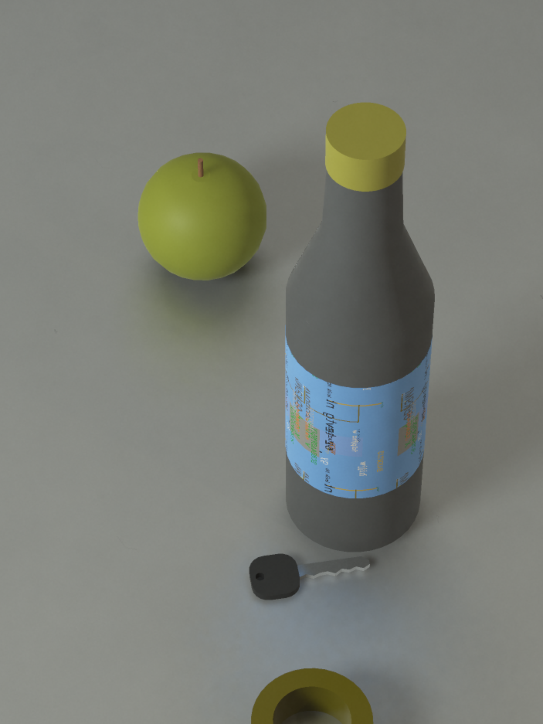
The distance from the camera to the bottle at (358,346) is 96.8 cm.
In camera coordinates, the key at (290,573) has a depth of 106.5 cm.
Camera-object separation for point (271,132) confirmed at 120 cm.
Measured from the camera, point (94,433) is 108.4 cm away.
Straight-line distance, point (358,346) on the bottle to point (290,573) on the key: 13.6 cm.
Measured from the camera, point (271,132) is 120 cm away.
